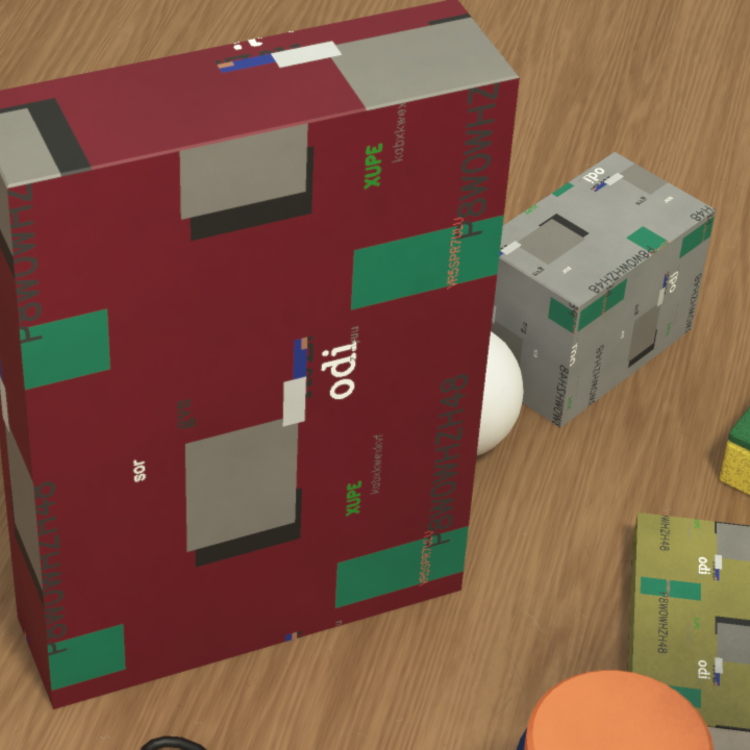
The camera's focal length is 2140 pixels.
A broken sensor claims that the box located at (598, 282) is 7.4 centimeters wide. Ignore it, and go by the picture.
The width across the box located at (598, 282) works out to 12 centimeters.
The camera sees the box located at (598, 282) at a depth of 101.3 centimeters.
